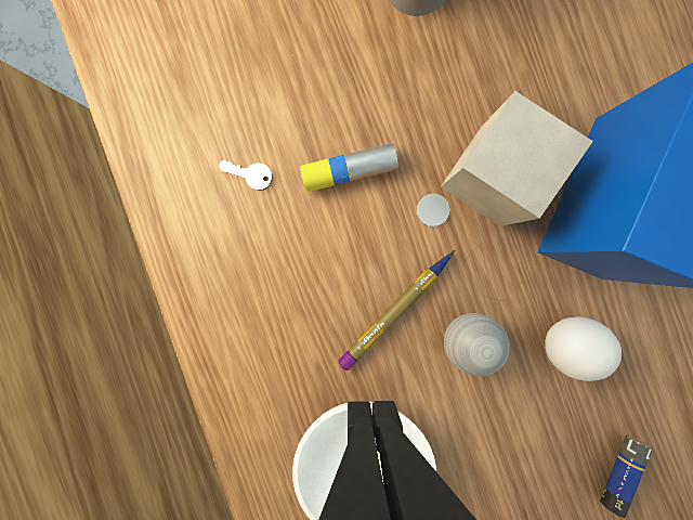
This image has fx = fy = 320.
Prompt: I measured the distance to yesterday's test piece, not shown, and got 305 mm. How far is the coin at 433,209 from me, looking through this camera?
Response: Maybe 229 mm.

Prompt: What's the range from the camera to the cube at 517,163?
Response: About 179 mm from the camera.

